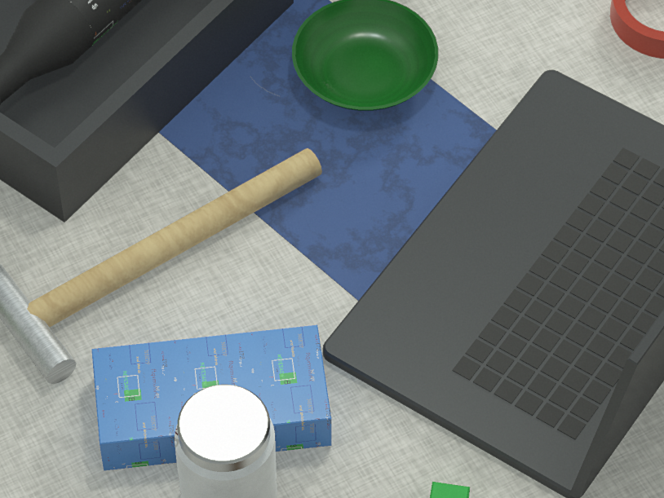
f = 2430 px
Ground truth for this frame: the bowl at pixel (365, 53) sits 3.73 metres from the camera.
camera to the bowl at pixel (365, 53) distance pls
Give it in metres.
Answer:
3.73 metres
